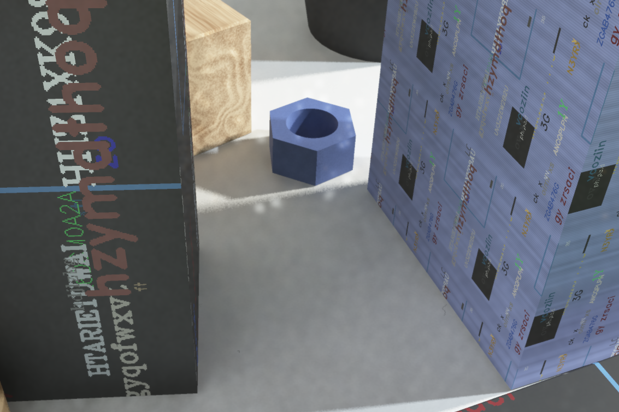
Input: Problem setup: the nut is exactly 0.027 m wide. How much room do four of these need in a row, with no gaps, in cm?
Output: That comes to 10.8 centimetres.
